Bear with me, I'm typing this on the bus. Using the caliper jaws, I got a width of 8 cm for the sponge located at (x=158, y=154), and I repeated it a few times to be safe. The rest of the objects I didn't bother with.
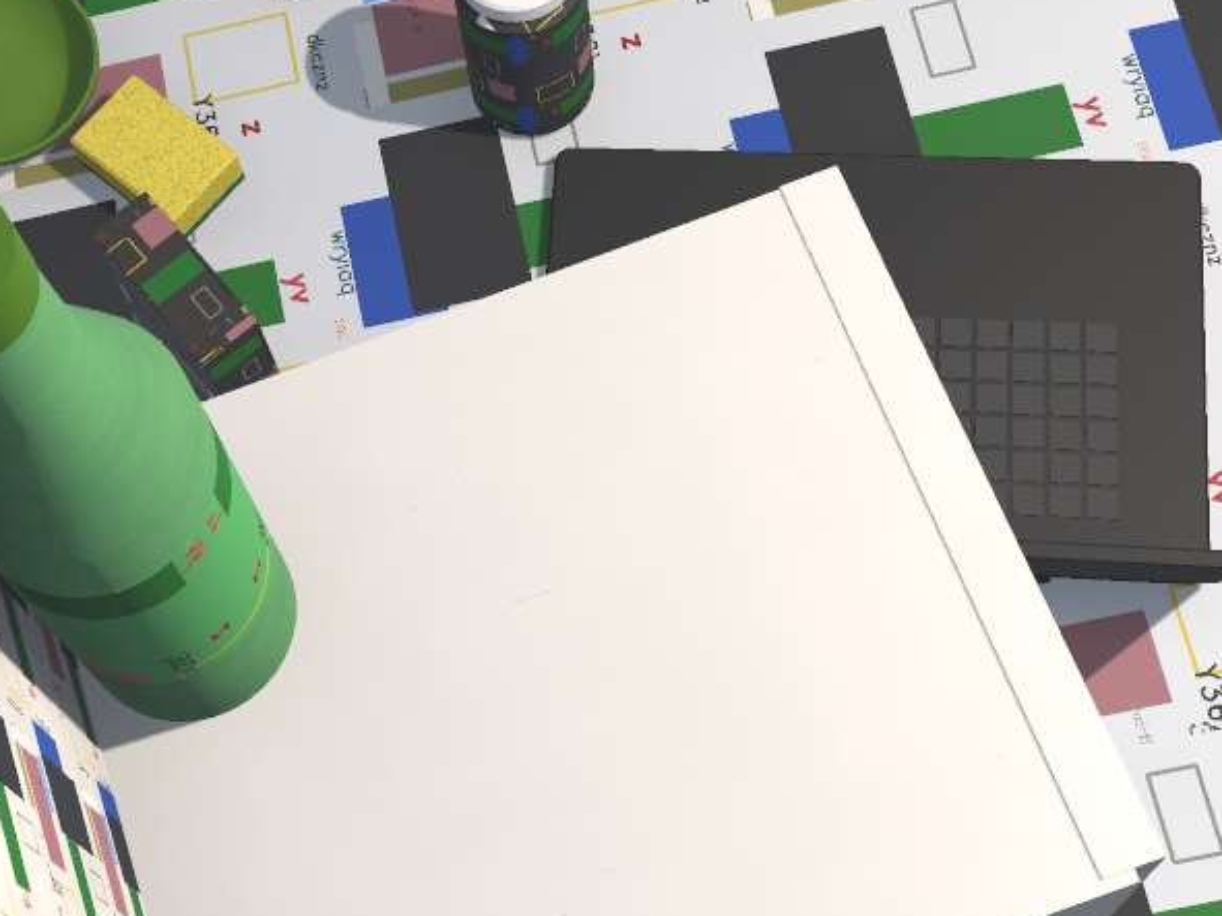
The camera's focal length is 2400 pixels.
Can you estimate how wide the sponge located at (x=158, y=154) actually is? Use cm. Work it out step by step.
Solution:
Actual span = 8.0 cm (your figure)
There's nothing to calculate: the width is 8.0 cm.
